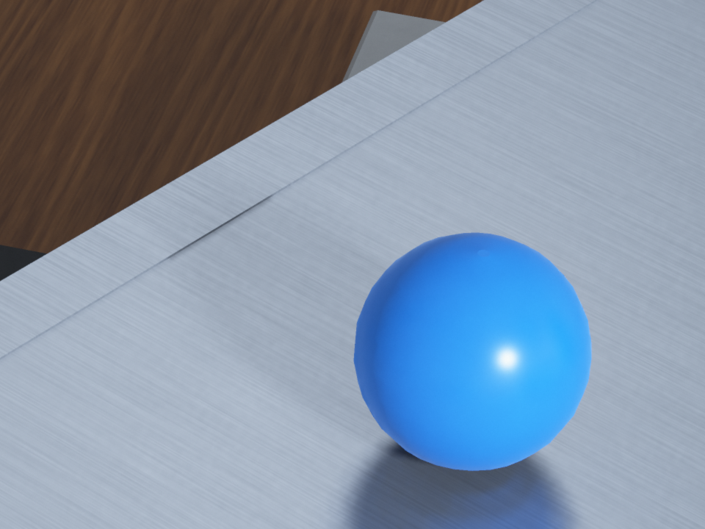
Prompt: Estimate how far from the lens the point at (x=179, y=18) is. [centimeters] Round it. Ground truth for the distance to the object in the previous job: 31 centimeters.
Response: around 314 centimeters

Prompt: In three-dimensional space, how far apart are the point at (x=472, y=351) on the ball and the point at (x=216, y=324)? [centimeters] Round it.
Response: around 8 centimeters

